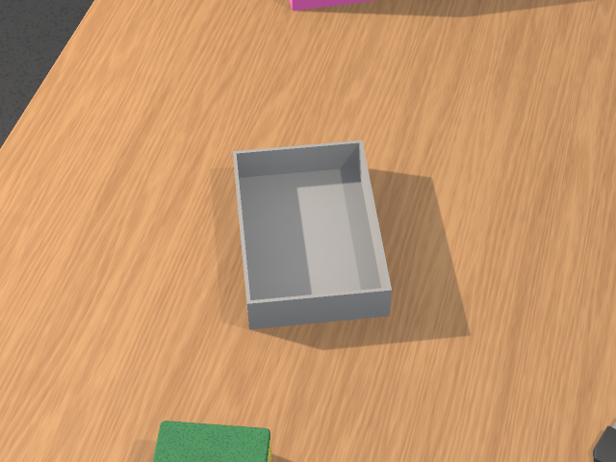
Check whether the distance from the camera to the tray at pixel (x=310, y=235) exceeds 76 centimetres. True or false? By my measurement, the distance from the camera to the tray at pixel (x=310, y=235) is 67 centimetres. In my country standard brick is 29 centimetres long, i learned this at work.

false

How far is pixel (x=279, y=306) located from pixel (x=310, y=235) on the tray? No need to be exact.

7 centimetres

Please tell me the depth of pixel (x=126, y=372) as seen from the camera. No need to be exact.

61 centimetres

